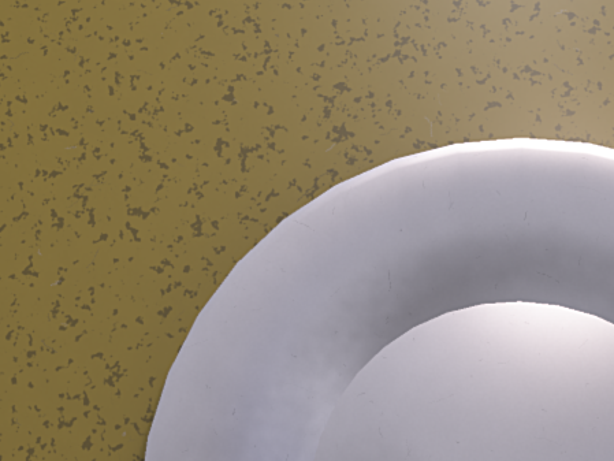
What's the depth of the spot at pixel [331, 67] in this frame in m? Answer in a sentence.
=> The z-distance from the camera to the spot at pixel [331, 67] is 0.29 meters.
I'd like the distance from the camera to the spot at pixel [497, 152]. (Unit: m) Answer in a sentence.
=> Relative to the camera, the spot at pixel [497, 152] sits at a depth of 0.265 meters.
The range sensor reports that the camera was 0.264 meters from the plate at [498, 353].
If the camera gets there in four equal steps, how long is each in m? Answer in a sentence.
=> Going by the figure you gave, it's 0.066 meters.
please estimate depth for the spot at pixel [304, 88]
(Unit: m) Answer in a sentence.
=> Along the camera's viewing axis, the spot at pixel [304, 88] is 0.289 meters out.
